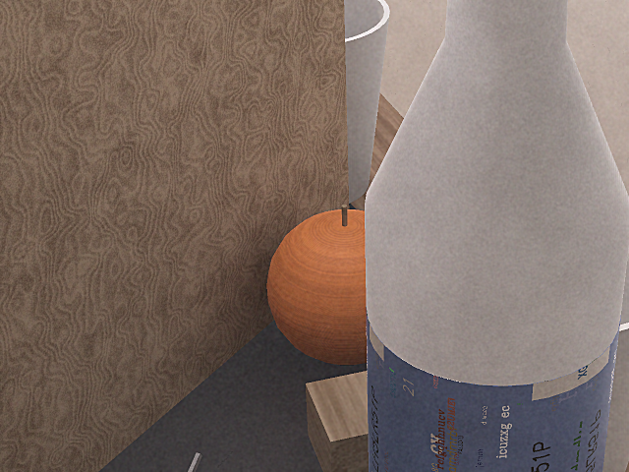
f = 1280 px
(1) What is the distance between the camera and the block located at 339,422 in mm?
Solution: 527 millimetres
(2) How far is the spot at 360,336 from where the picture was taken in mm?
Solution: 568 millimetres
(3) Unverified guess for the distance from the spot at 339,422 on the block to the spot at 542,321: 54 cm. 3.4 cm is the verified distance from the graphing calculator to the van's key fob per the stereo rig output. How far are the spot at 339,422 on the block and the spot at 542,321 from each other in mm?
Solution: 195 millimetres
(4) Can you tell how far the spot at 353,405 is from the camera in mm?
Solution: 535 millimetres
